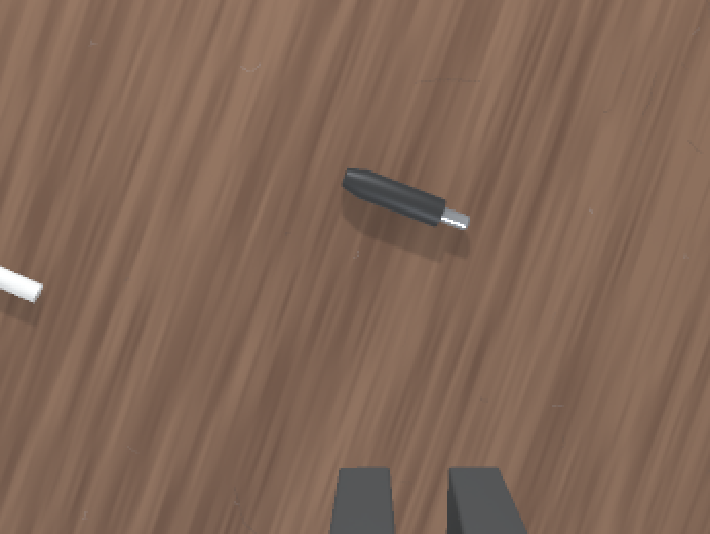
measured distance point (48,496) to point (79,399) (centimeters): 3.6
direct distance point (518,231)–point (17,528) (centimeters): 21
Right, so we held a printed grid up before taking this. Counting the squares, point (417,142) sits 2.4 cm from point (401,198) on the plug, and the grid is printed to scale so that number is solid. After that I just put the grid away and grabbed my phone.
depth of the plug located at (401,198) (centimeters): 31.7
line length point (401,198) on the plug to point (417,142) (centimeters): 2.4
